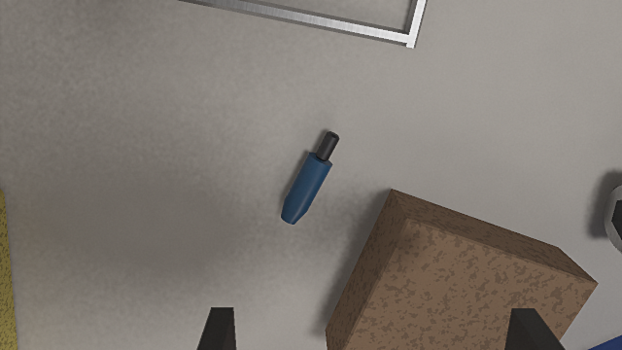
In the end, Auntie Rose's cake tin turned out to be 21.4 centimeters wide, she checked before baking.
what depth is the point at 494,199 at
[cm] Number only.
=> 18.8
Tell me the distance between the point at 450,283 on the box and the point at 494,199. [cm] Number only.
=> 4.4
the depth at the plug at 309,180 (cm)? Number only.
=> 17.1
